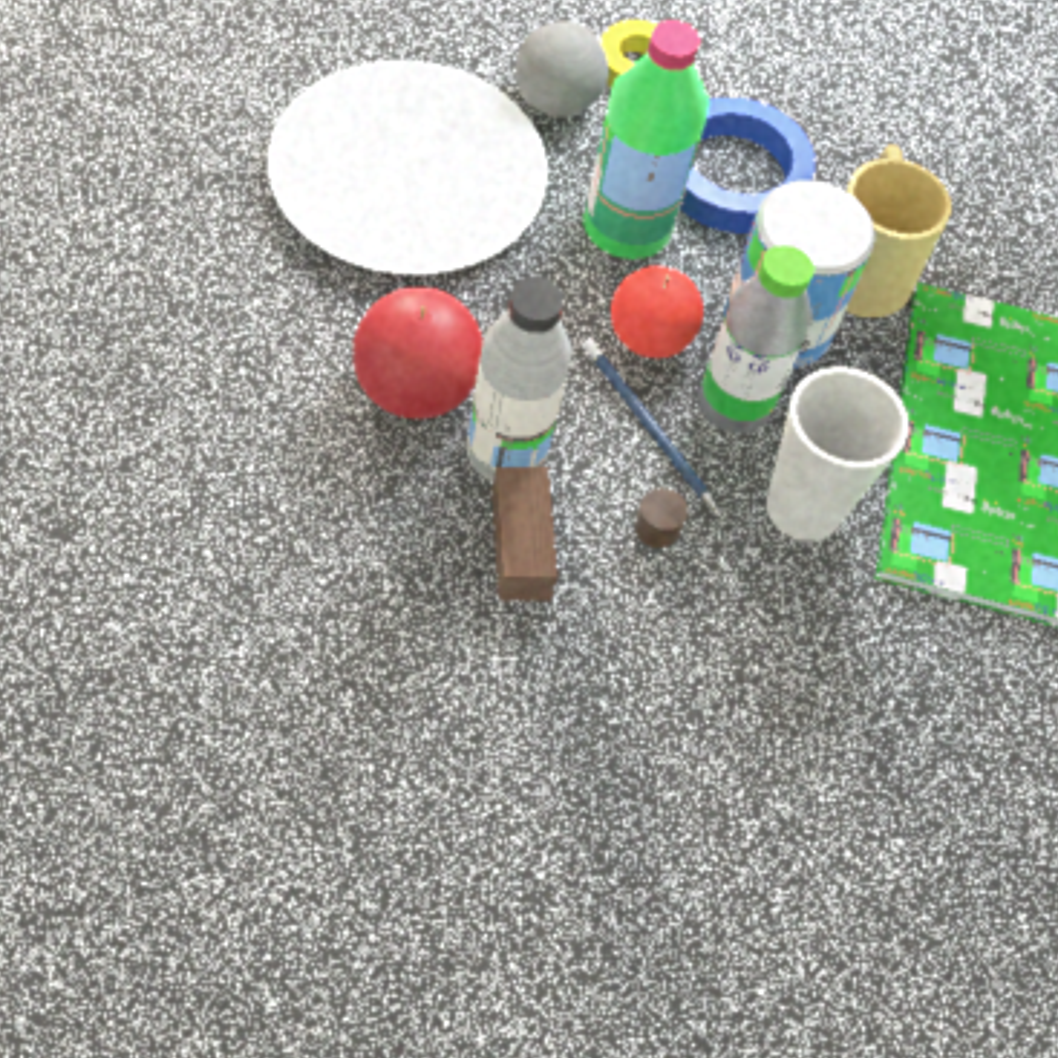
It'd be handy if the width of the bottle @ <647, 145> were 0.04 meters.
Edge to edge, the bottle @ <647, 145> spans 0.06 meters.
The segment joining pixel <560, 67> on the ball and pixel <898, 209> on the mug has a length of 0.25 meters.
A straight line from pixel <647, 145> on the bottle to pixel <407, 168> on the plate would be 0.19 meters long.
